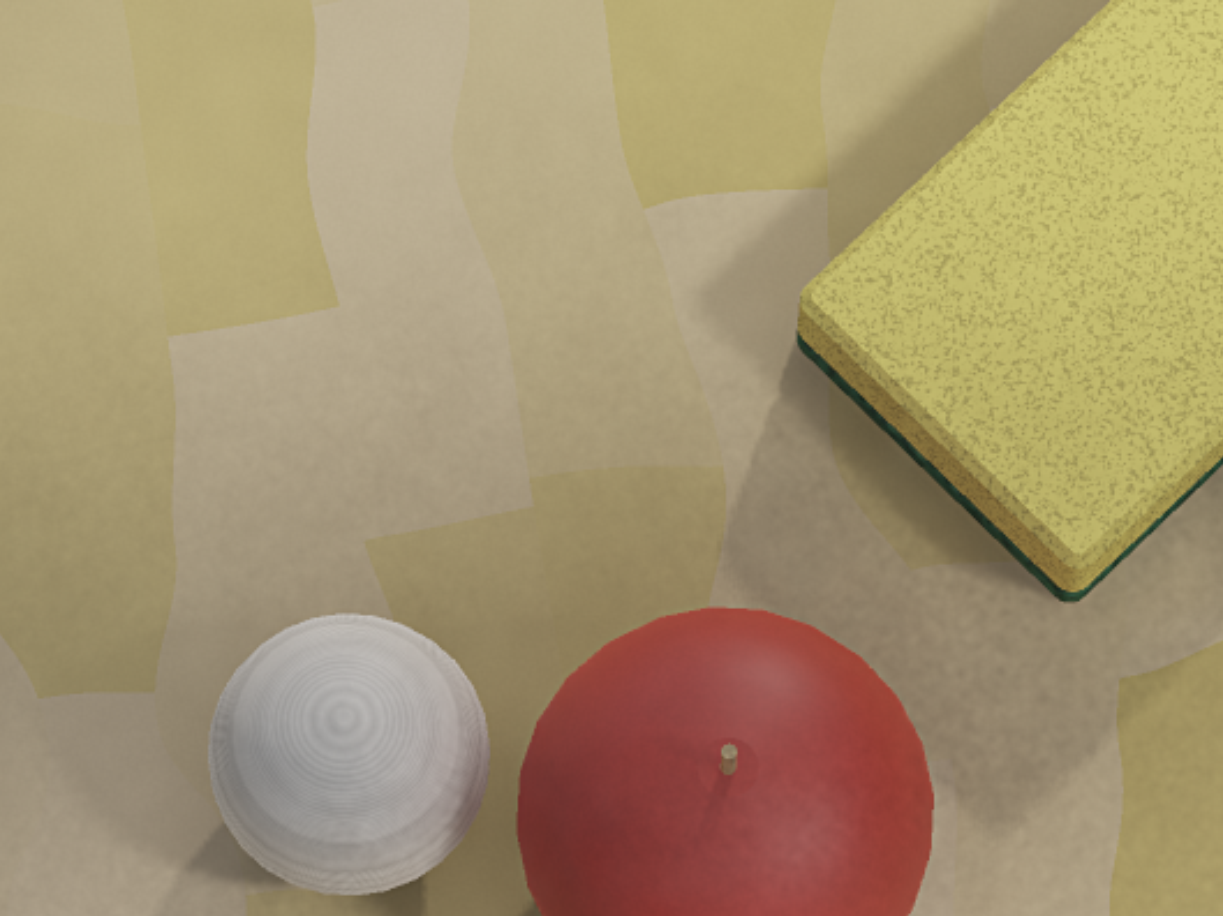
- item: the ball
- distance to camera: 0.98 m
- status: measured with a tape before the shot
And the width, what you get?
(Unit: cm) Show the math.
Distance = 98.0 cm (given)
Edges: (209, 754), (488, 754)
Apparent size = 488 - 209 = 279 px
Focal length ~ 6650 px
Real size = distance * apparent size / focal length = 98.0 * 279 / 6650 = 4.1 cm
